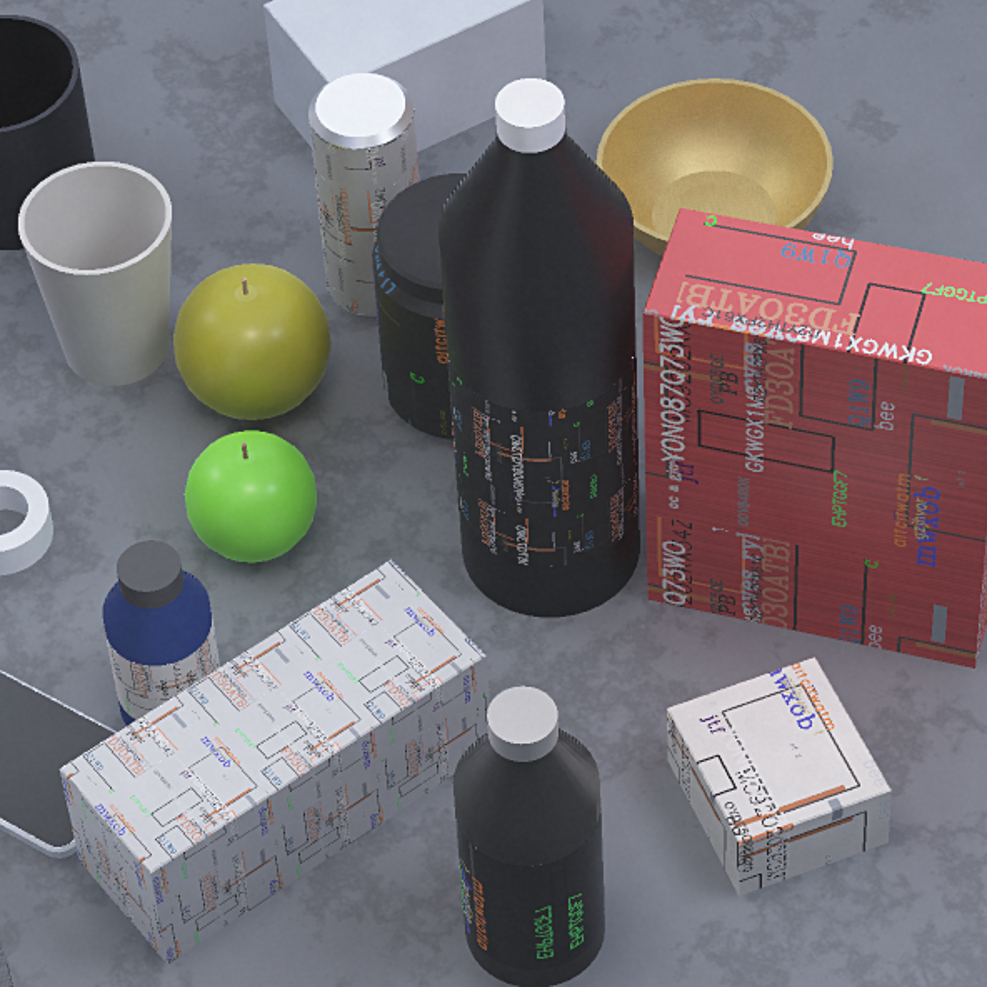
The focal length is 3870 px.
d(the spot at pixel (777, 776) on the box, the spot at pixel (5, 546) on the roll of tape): 41 cm
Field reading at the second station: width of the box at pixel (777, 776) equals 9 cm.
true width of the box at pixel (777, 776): 9 cm
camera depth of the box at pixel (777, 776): 191 cm
